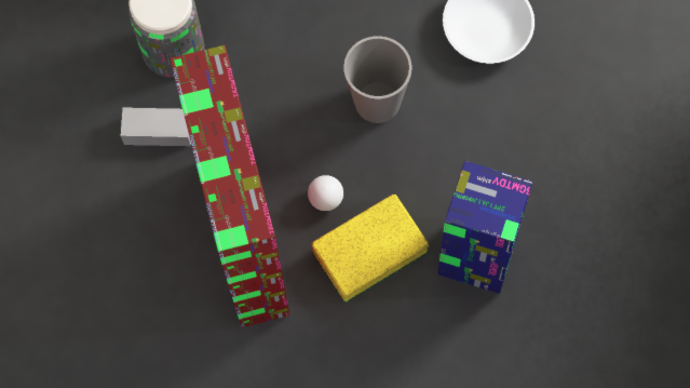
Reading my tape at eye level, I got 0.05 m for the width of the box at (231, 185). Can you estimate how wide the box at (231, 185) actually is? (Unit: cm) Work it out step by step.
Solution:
Physical span ~ 5.0 cm, as given
So the width is 5.0 cm.
